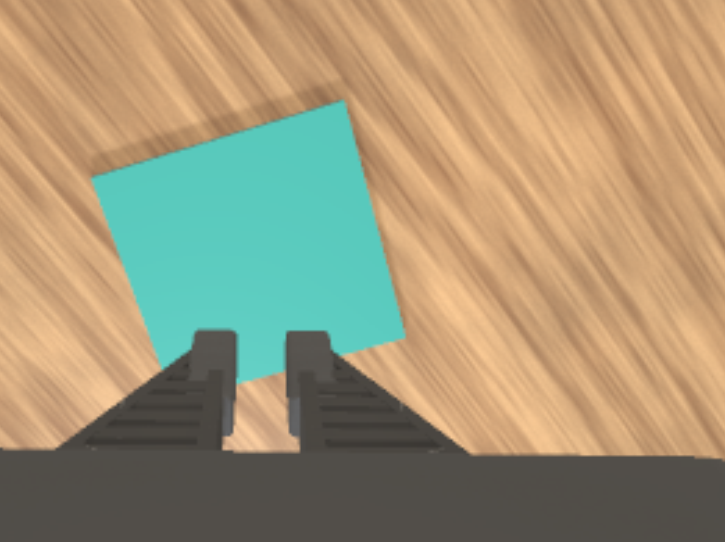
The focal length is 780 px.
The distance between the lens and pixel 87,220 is 0.21 m.
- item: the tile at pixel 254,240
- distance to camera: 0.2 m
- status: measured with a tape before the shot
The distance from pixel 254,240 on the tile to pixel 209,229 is 0.012 m.
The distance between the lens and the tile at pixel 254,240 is 0.2 m.
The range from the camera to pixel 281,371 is 0.214 m.
